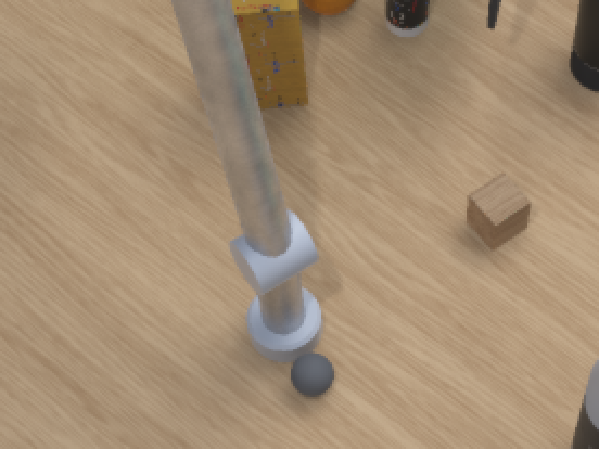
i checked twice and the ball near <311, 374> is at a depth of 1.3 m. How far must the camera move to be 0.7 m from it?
0.6 m
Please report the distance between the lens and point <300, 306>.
around 1.3 m
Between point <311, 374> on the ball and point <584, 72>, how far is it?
around 0.4 m
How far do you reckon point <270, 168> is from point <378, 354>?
around 0.27 m
